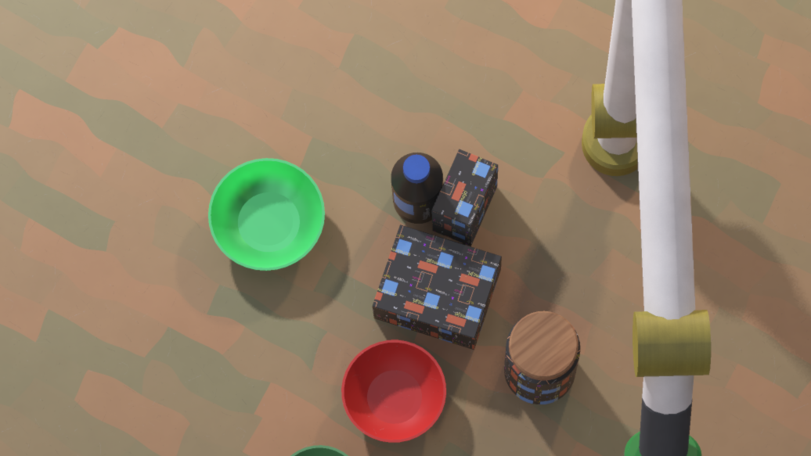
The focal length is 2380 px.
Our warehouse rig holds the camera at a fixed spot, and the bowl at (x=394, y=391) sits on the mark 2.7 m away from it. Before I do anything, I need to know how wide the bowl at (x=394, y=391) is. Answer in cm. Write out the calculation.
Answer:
Distance from the camera = 270.0 cm, as given
Edges: (341, 391), (445, 391)
Span in the image = 445 - 341 = 104 px
Actual span = distance from the camera * span in the image / focal length = 270.0 * 104 / 2380 = 11.8 cm
